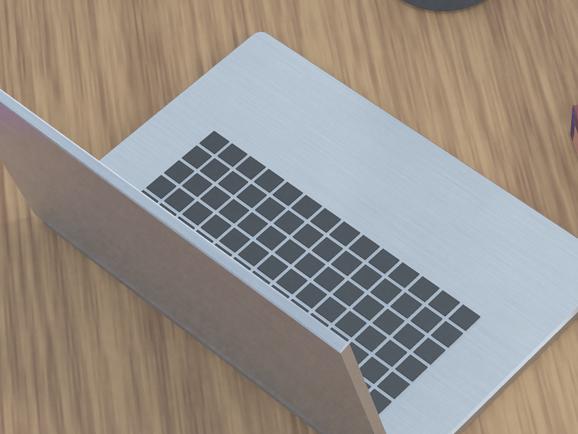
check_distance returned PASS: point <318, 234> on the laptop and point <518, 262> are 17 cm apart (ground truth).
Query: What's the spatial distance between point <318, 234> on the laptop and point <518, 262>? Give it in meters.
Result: 0.17
